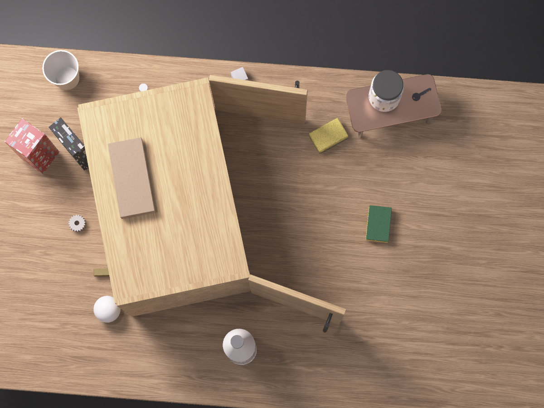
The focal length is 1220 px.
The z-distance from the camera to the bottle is 2.77 meters.
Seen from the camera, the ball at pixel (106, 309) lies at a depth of 3.02 meters.
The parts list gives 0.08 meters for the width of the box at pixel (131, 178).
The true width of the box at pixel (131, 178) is 0.08 meters.
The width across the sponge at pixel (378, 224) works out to 0.06 meters.
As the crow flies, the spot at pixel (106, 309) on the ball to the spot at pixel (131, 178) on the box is 0.38 meters.
